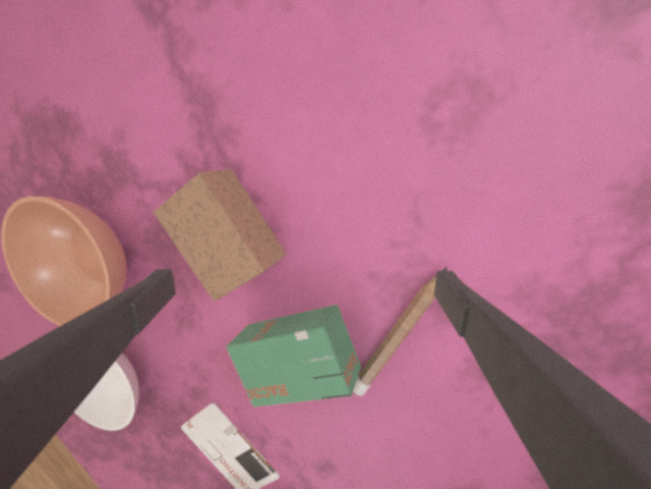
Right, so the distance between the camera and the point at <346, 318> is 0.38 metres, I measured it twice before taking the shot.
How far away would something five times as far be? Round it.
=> 1.9 metres.
